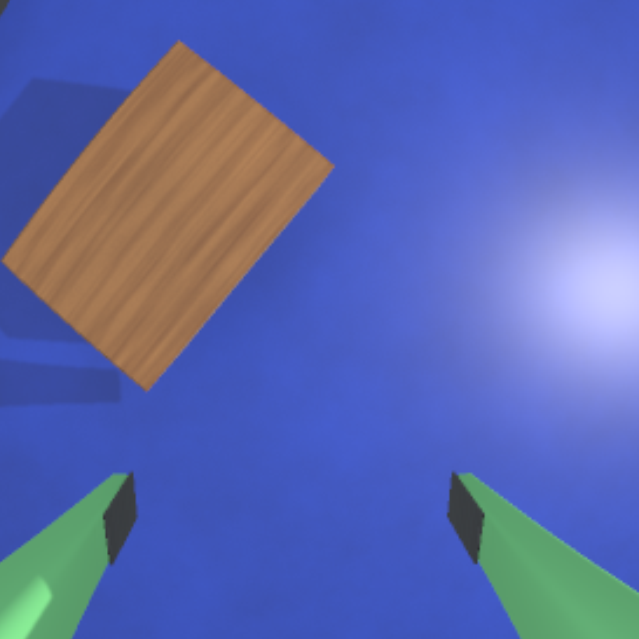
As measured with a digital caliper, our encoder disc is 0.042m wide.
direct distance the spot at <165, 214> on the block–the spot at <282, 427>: 0.121m
